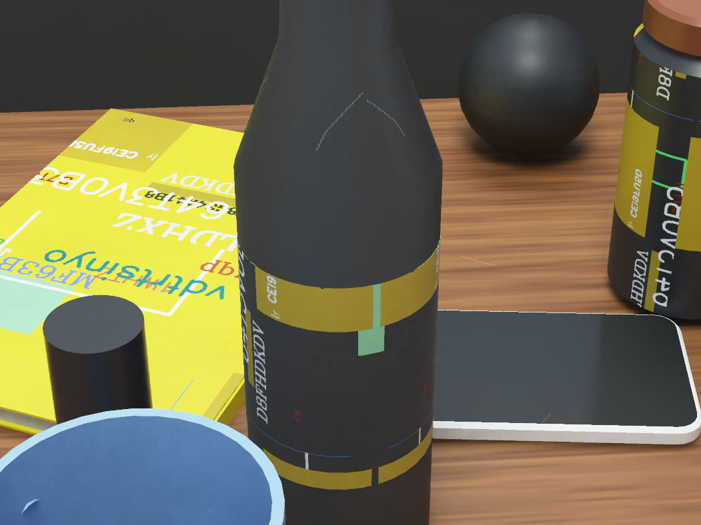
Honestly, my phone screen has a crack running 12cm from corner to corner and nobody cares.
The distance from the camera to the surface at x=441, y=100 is 75cm.
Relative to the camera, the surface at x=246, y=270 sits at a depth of 42cm.
